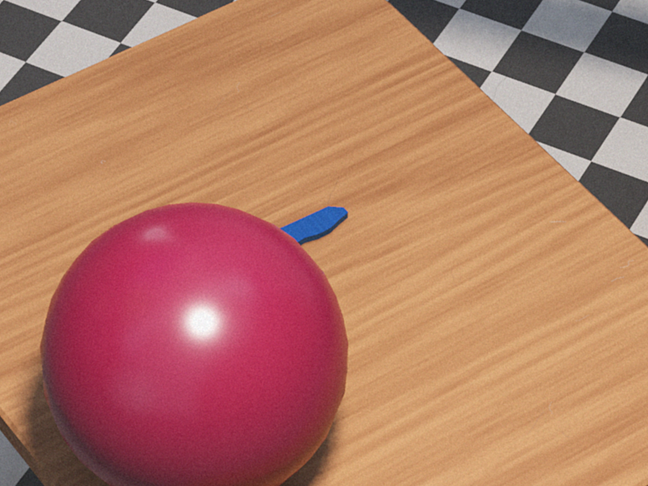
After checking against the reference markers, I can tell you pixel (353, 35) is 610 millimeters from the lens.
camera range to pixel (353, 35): 610 millimeters
